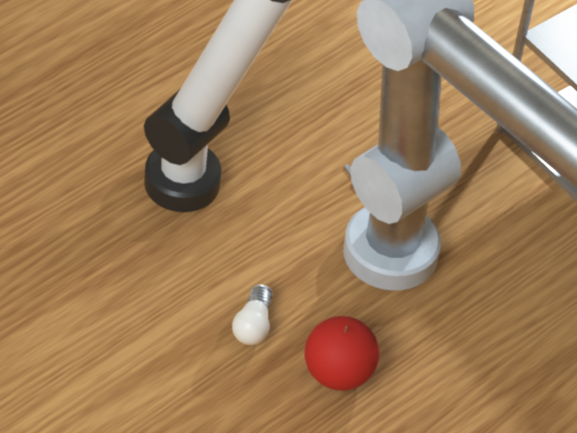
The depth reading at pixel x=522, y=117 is 2.58 m.
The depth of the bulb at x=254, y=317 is 2.82 m.
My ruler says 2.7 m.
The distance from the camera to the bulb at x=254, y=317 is 2.7 m.
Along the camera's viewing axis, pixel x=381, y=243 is 2.77 m out.
